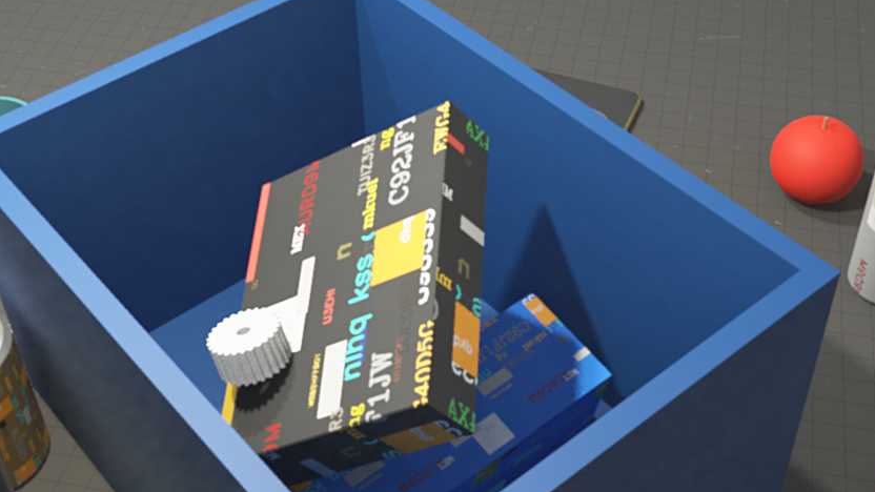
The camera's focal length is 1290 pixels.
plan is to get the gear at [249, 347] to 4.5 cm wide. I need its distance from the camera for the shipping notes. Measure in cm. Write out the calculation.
Actual span ≈ 4.0 cm
Edge pixels: (214, 360), (285, 334)
Span in the image = sqrt((285 - 214)^2 + (360 - 334)^2) = 76 px
Distance from the camera = focal length * actual span / span in the image = 1290 * 4.0 / 76 = 67.9 cm
